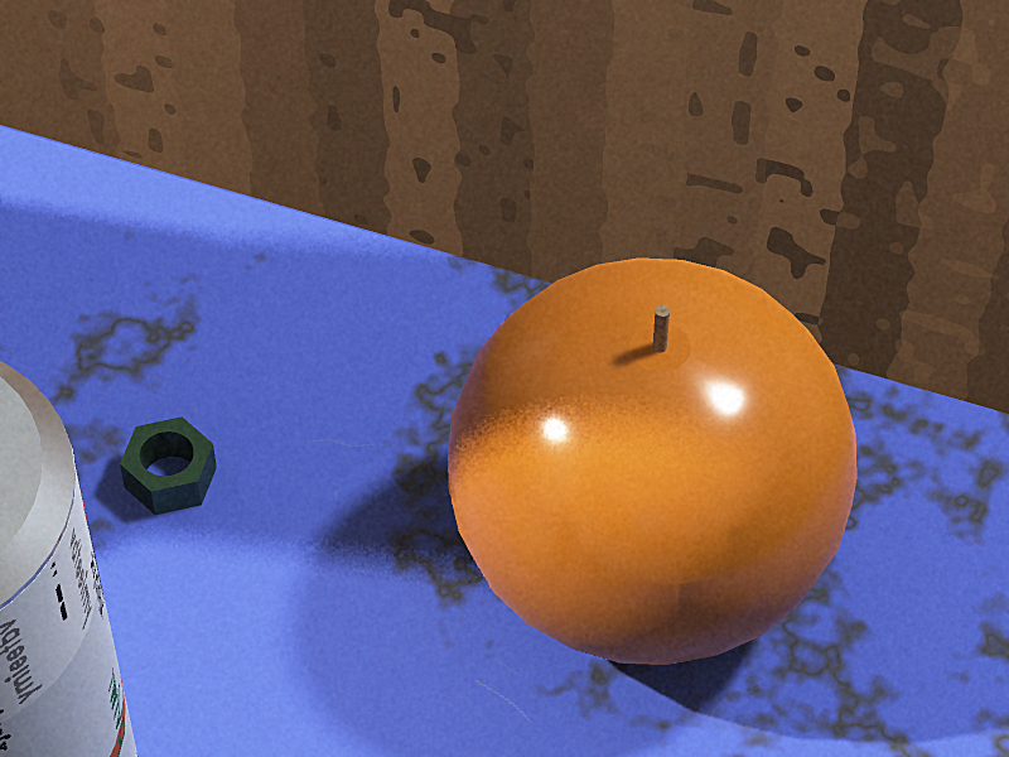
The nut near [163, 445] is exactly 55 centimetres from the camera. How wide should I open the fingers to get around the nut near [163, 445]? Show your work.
Distance from the camera = 55.0 cm, as given
Opposite edges: (123, 475), (213, 456)
Size in pixels = √((213 − 123)² + (475 − 456)²) = 92 px
Focal length ≈ 2810 px
Actual size = distance from the camera × size in pixels ÷ focal length = 55.0 × 92 ÷ 2810 = 1.8 cm
